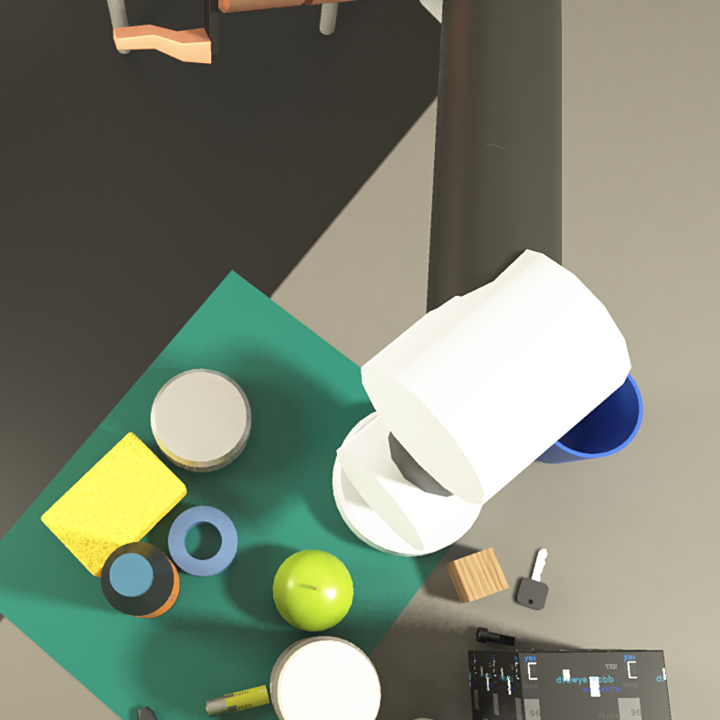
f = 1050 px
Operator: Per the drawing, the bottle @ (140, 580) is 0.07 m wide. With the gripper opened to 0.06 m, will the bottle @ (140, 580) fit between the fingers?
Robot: no
